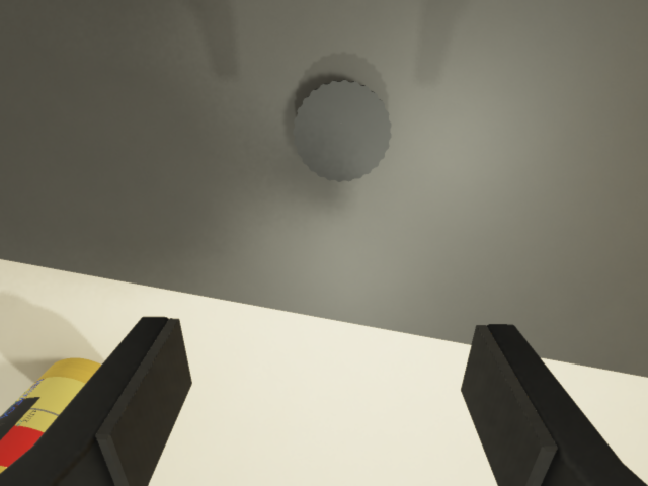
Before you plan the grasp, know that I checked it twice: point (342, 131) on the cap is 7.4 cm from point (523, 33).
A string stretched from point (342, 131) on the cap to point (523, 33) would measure 7.4 cm.
